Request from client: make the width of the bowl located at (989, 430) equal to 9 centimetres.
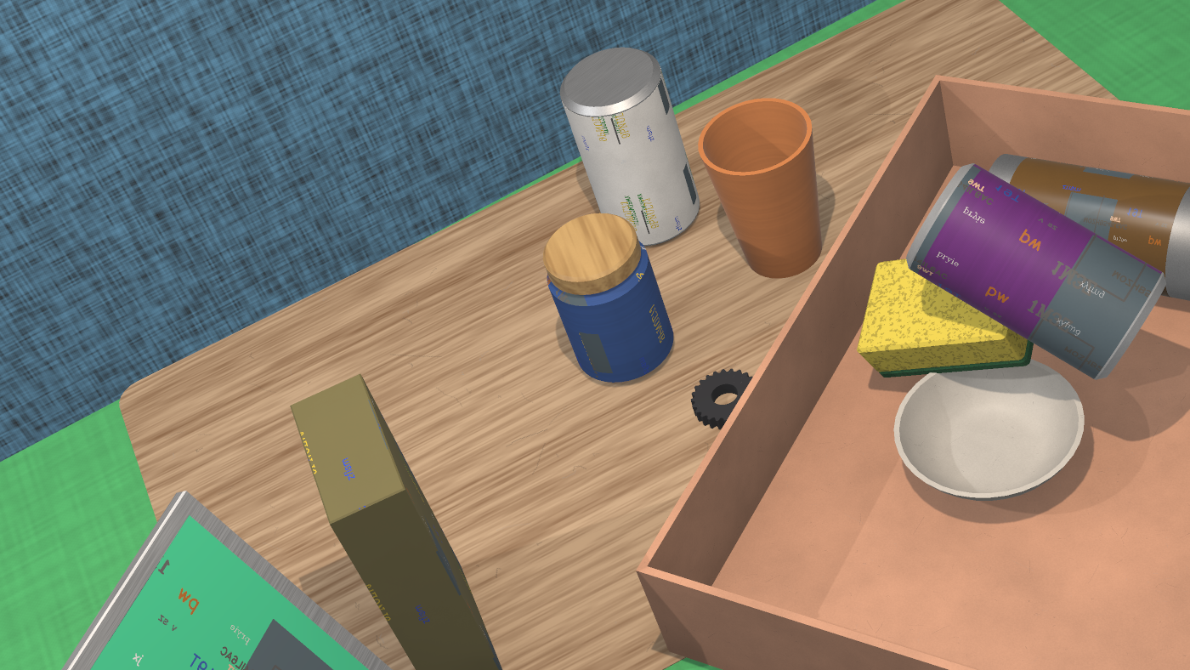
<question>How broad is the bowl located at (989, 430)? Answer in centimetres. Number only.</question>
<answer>10</answer>
